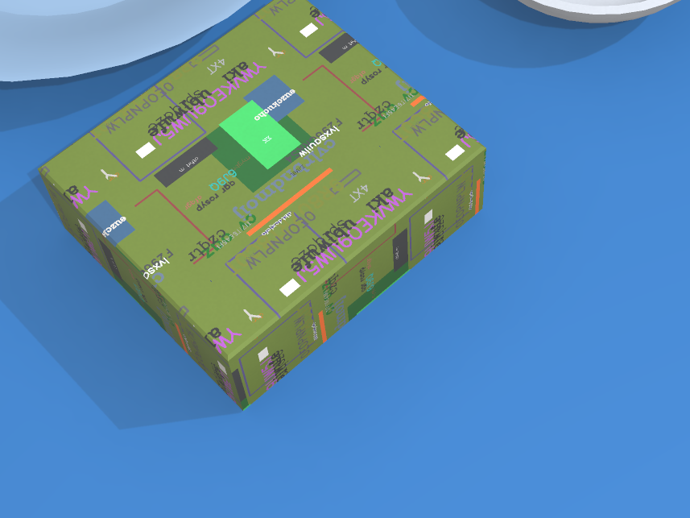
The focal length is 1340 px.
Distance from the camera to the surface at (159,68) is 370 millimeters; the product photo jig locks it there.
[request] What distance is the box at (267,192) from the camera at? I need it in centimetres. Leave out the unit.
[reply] 31.4
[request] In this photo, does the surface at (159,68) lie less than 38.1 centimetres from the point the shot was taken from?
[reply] yes
